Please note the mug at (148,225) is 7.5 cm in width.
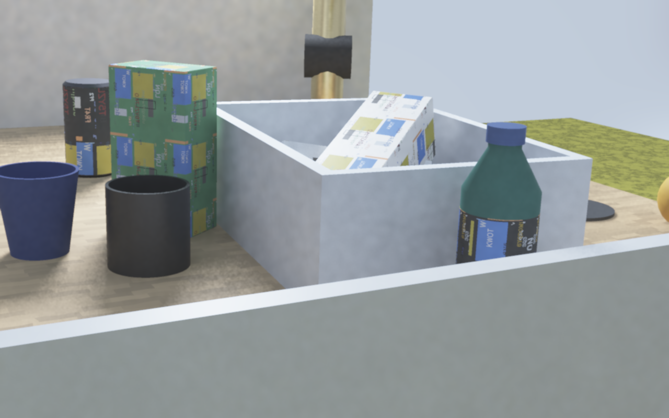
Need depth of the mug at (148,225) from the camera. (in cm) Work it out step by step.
Actual size = 7.5 cm (your figure)
Edge pixels: (106, 226), (189, 225)
Size in pixels = sqrt((189 - 106)^2 + (226 - 225)^2) = 83 px
Focal length: about 920 px
Depth = focal length * actual size / size in pixels = 920 * 7.5 / 83 = 83.1 cm
